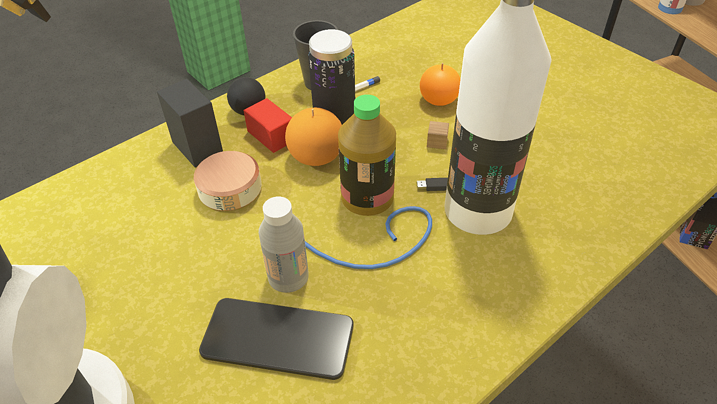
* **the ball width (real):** 2.1 in
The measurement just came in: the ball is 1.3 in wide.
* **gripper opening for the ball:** 1.3 in
